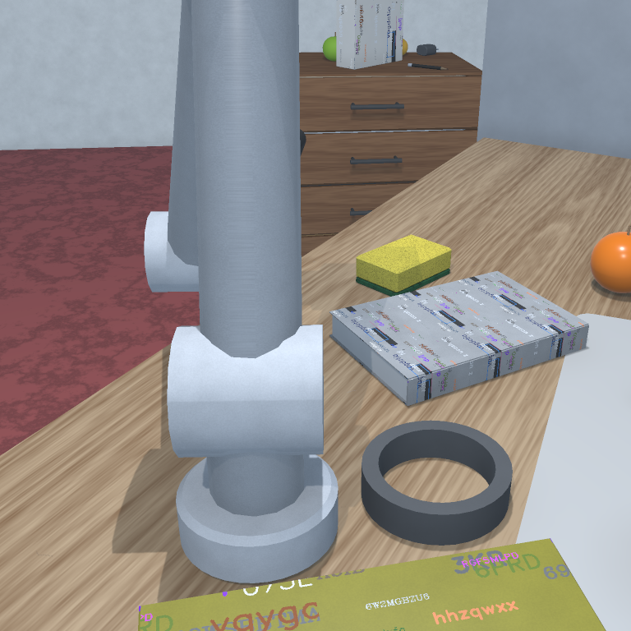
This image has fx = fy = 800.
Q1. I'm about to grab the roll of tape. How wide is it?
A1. 9.3 cm.

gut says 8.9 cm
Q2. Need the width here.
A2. 9.3 cm.

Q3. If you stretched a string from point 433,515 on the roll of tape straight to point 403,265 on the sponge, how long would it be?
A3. 35.4 cm.

